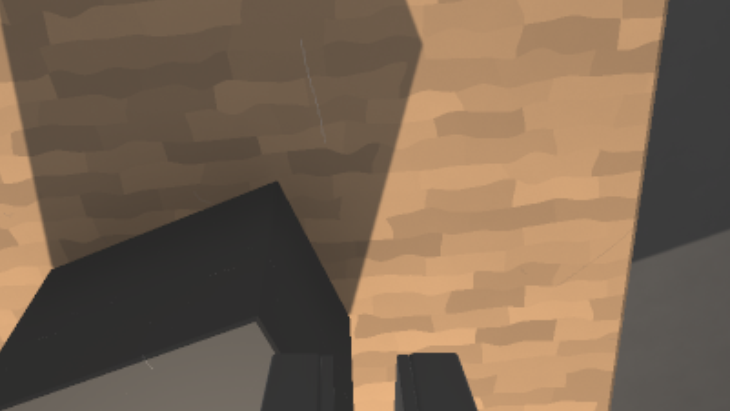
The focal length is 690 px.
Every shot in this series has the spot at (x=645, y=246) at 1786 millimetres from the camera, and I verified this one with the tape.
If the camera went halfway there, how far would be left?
893 millimetres
